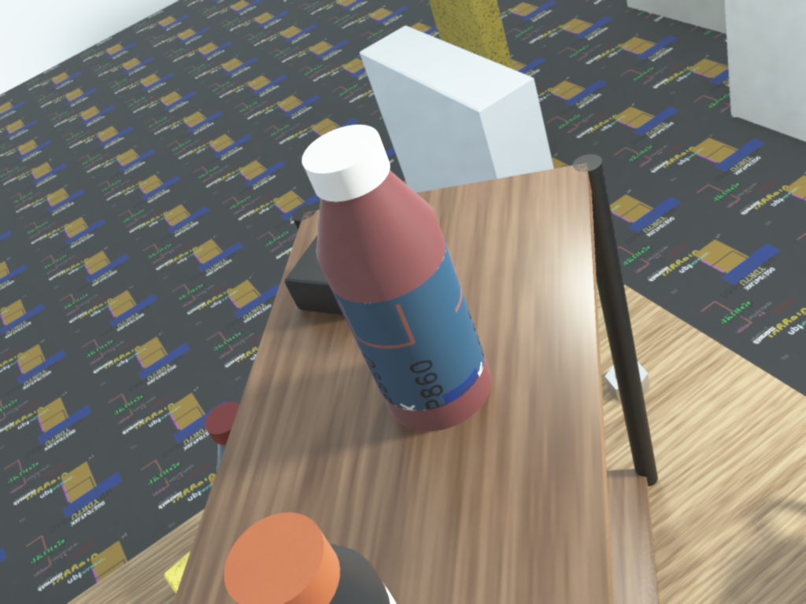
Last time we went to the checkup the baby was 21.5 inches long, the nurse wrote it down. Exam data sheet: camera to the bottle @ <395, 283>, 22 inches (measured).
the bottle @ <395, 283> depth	22 inches
